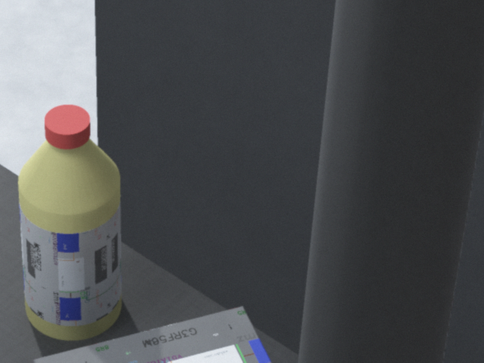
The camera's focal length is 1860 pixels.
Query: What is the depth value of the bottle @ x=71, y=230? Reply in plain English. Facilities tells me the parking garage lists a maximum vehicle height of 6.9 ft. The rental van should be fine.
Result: 4.1 ft from the camera.
